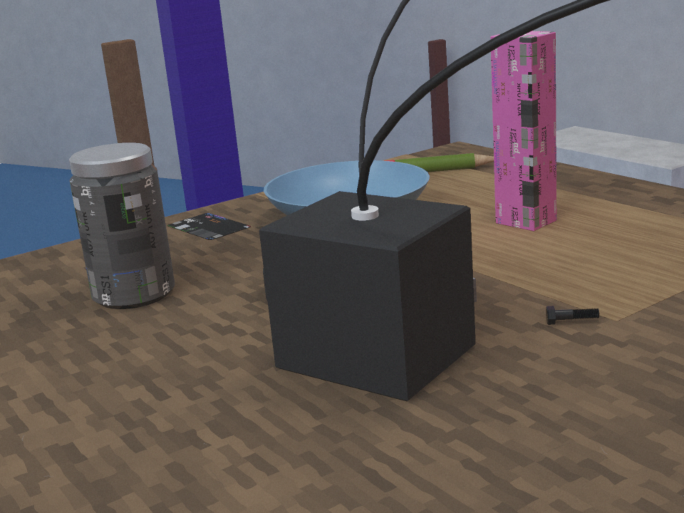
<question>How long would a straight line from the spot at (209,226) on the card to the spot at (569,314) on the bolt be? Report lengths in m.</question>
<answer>The straight-line distance between the spot at (209,226) on the card and the spot at (569,314) on the bolt is 0.45 m.</answer>
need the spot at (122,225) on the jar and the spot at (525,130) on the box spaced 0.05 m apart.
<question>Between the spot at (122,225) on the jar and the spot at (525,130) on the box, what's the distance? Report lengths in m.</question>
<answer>The 3D distance between the spot at (122,225) on the jar and the spot at (525,130) on the box comes to 0.38 m.</answer>
